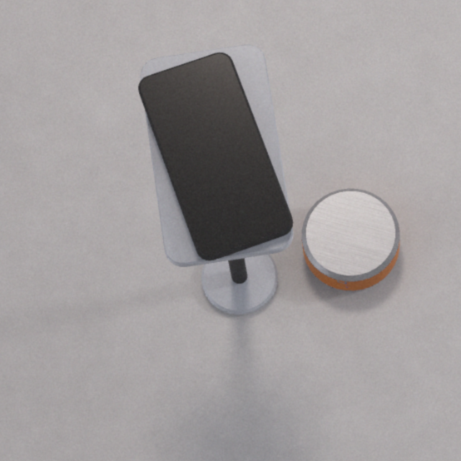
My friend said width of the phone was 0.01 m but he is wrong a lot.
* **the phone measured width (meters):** 0.07
